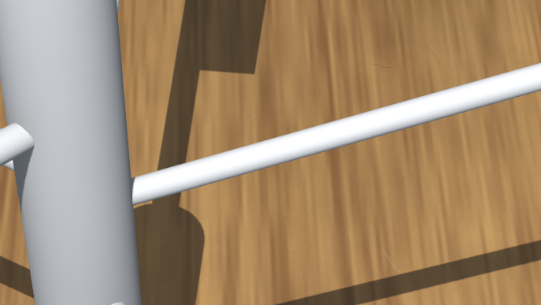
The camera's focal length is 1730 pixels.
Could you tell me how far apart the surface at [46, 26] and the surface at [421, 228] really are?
294 millimetres.
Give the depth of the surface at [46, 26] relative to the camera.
361 millimetres.
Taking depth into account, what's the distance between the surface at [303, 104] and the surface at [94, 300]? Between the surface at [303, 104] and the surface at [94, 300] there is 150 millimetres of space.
150 millimetres.
